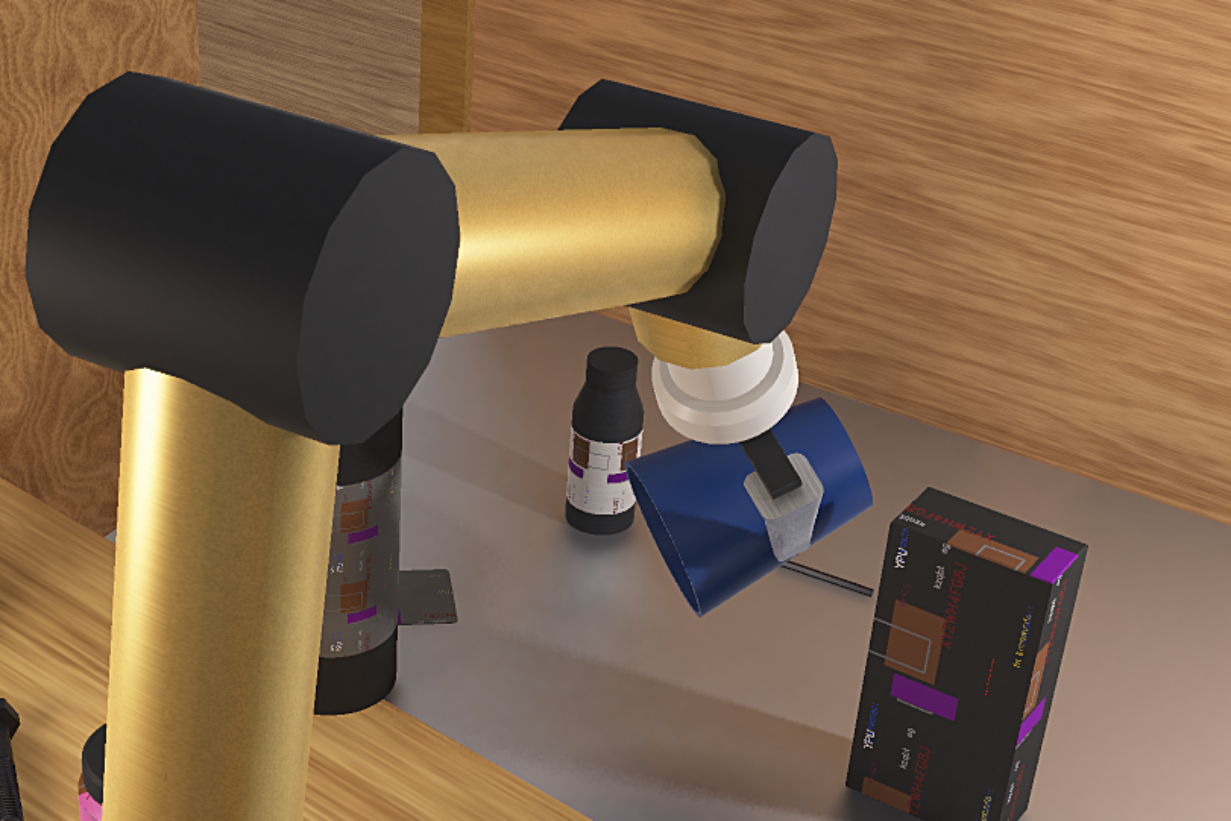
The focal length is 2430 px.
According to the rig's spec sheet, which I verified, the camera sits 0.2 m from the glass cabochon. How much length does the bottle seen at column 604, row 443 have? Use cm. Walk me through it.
Distance from the camera ≈ 145.5 cm
Edges: (598, 535), (613, 347)
Size in pixels = √((613 - 598)² + (535 - 347)²) = 189 px
True size = distance from the camera · size in pixels / focal length = 145.5 · 189 / 2430 = 11.3 cm
